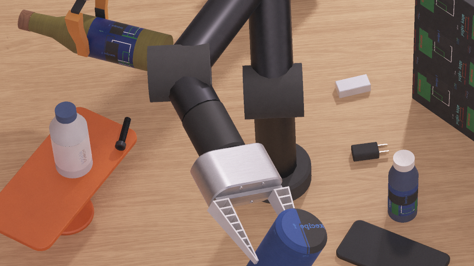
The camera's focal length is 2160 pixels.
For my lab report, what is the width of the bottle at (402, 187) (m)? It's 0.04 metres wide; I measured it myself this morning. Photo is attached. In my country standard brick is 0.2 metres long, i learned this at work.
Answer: 0.04 metres
